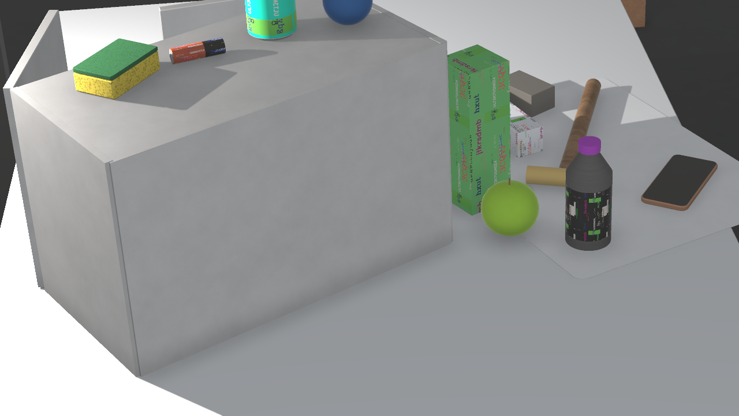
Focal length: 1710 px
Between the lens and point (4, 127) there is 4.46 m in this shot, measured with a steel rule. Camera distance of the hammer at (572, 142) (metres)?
3.31 m
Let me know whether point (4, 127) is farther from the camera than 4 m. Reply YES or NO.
YES
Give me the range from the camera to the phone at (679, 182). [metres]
3.2 m
